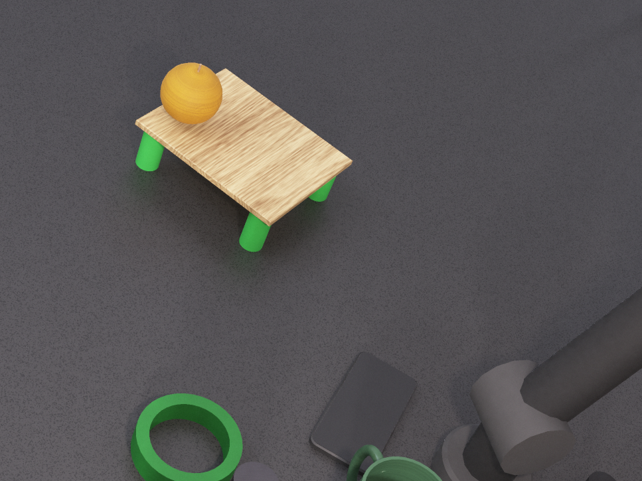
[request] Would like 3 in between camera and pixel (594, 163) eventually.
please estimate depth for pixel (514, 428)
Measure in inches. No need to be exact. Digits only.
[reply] 45
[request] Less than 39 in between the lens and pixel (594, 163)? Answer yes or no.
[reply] no
